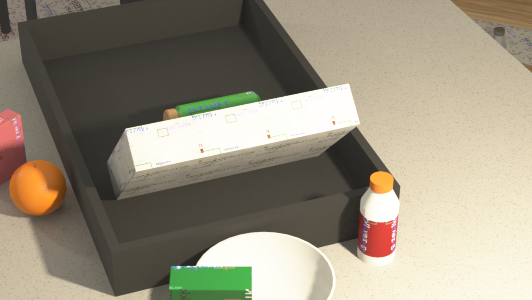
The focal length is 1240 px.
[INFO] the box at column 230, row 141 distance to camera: 161 centimetres.
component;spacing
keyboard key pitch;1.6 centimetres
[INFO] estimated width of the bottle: 5 centimetres.
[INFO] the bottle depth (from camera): 161 centimetres.
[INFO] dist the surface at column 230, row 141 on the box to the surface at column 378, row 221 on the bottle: 22 centimetres.
